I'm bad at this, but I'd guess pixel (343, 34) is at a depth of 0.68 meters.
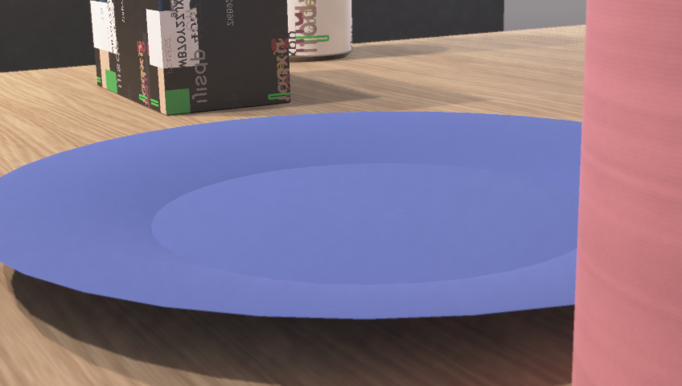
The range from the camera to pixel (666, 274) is 0.12 meters.
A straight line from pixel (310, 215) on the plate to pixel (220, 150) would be 0.07 meters long.
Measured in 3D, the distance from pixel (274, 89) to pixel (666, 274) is 0.39 meters.
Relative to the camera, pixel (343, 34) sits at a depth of 0.69 meters.
